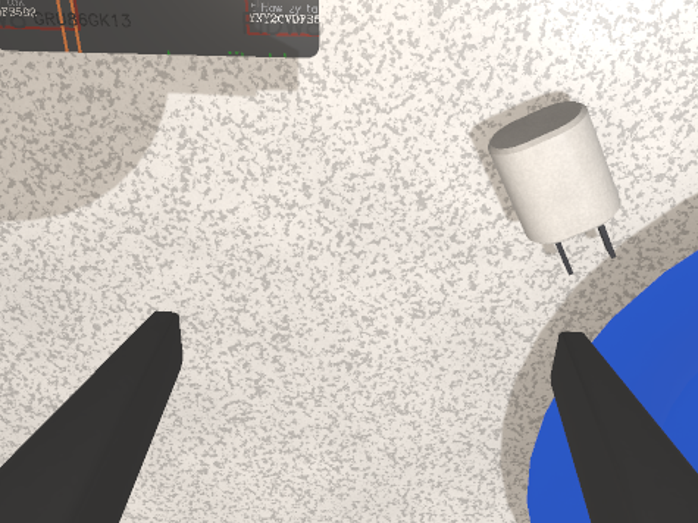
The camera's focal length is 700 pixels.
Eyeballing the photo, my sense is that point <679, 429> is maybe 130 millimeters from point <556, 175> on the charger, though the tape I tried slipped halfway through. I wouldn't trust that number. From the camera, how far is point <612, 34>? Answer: Its depth is about 178 millimeters.
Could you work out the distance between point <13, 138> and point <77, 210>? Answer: About 26 millimeters.
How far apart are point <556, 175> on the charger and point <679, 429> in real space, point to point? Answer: 119 millimeters or so.
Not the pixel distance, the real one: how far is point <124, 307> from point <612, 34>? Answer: Close to 167 millimeters.
